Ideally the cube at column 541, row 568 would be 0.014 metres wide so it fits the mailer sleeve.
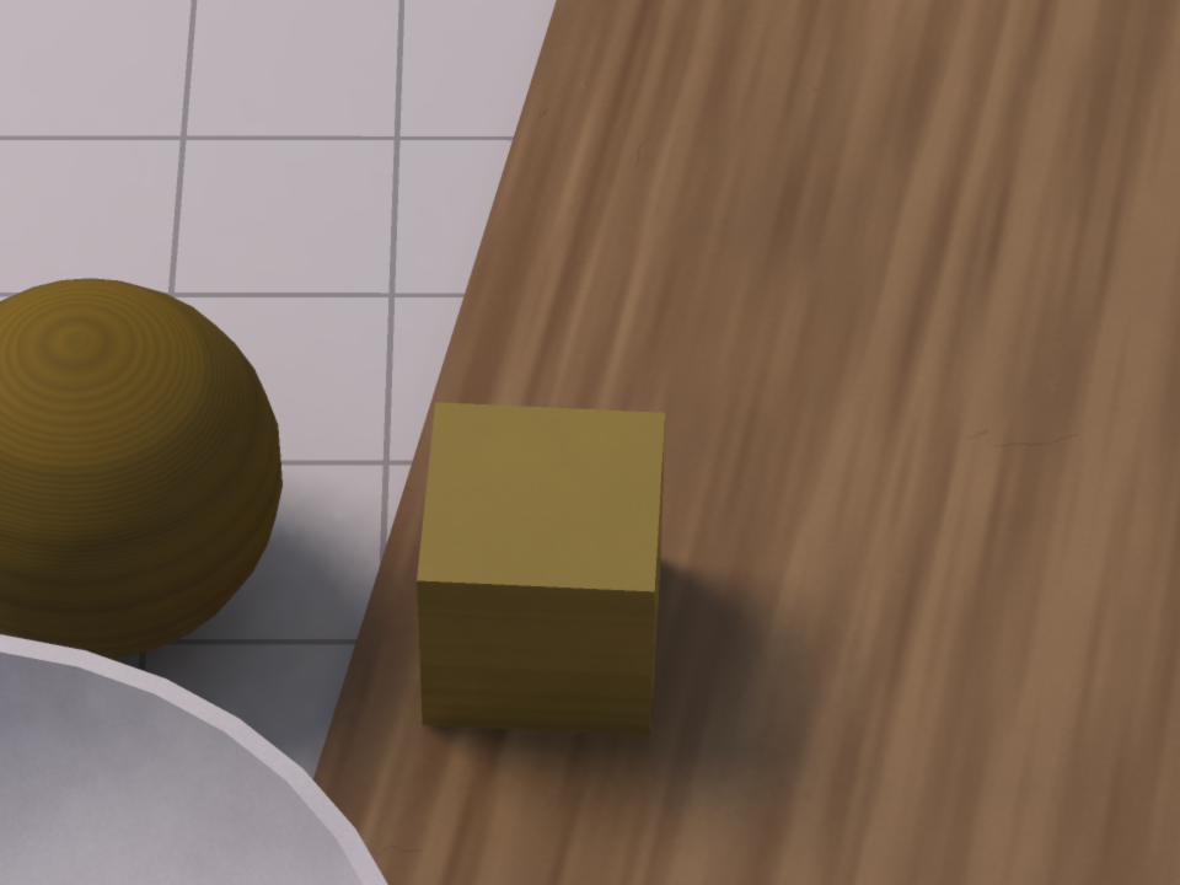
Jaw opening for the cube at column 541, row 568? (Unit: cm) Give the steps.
Depth: about 63.2 cm
Endpoints: (419, 562), (659, 574)
Apparent size = sqrt((659 - 419)^2 + (574 - 562)^2) = 240 px
Focal length: about 4400 px
Actual size = depth * apparent size / focal length = 63.2 * 240 / 4400 = 3.4 cm
